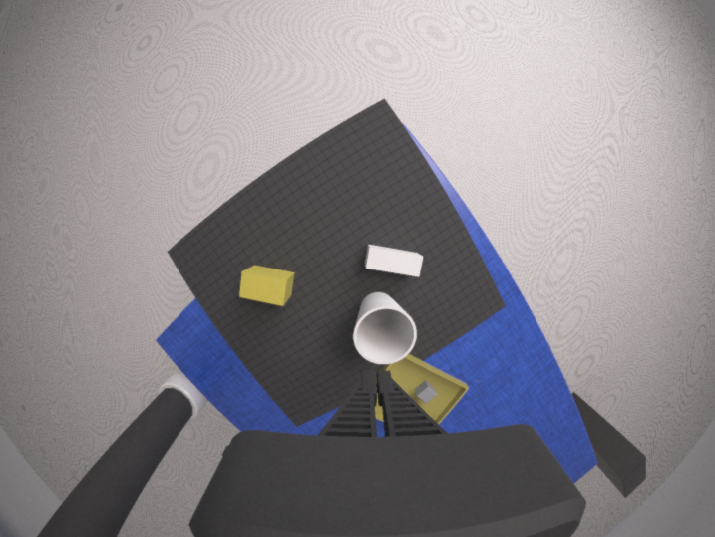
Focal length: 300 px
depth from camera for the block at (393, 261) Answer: 39.8cm or so.
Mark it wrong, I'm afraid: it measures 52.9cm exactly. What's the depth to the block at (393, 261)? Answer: Depth: 52.9cm.
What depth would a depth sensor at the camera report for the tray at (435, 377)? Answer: It's 62.3cm away.
